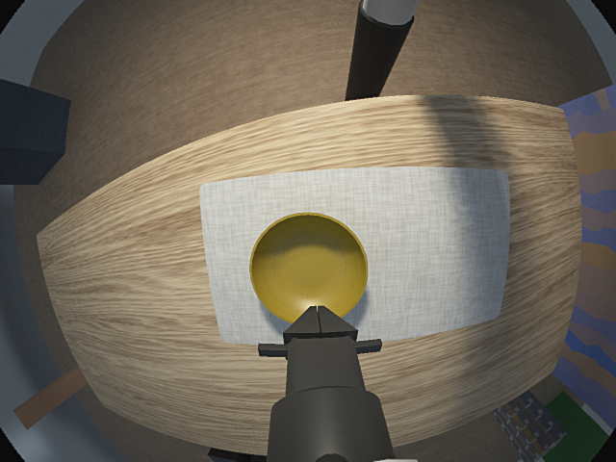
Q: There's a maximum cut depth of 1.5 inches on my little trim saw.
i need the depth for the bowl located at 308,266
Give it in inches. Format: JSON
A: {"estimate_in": 11.1}
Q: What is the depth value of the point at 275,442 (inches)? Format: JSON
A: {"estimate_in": 2.6}
